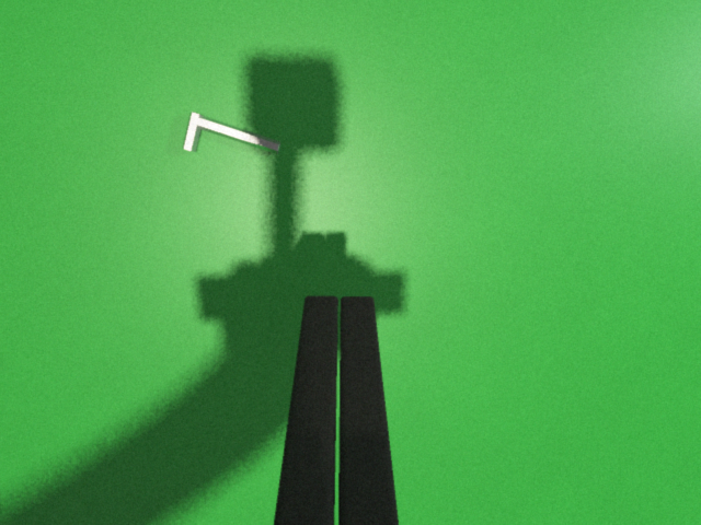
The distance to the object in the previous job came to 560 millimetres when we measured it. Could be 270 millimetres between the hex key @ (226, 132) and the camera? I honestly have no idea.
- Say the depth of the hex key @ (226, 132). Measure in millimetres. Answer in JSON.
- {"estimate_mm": 170}
